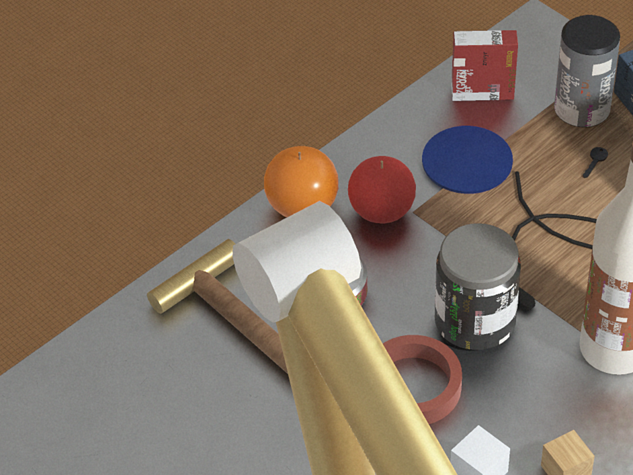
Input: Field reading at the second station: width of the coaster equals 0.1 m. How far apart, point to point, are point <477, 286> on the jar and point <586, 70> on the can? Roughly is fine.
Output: 0.3 m
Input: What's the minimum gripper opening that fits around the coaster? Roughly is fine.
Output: 0.1 m
